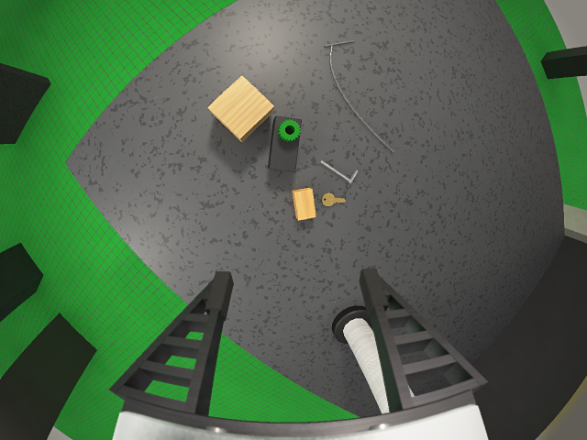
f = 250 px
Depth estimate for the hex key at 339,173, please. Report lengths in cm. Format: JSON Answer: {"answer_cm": 39.7}
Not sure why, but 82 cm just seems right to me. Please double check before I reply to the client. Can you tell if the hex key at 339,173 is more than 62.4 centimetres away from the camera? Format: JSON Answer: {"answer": false}
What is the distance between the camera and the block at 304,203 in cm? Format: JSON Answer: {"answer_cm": 38}
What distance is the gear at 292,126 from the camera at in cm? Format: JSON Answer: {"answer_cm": 32.4}
